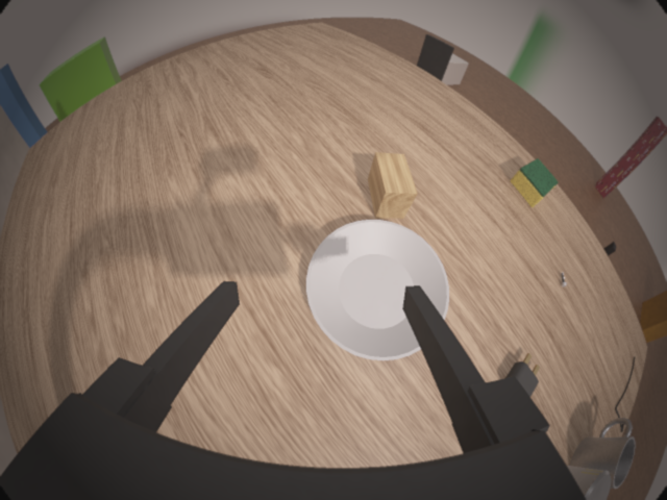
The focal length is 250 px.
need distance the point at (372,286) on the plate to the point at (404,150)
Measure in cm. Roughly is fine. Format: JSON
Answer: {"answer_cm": 23}
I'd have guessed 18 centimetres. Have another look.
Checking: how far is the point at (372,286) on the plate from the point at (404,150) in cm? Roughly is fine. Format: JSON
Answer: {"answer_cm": 23}
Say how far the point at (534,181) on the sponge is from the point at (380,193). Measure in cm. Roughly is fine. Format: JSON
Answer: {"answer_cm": 29}
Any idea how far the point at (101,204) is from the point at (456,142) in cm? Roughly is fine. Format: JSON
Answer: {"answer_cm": 61}
